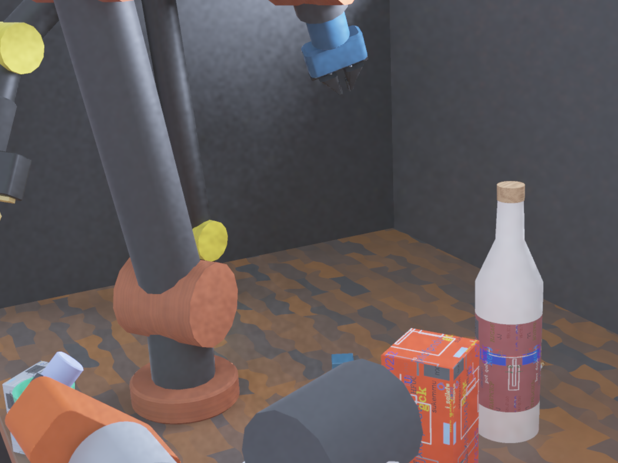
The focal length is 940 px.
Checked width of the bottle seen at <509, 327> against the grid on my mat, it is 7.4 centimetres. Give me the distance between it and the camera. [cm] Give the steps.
True size ~ 7.4 cm (as stated)
Edges: (475, 312), (542, 312)
Size in pixels = 542 - 475 = 67 px
Depth = focal length * true size / size in pixels = 940 * 7.4 / 67 = 103.8 cm
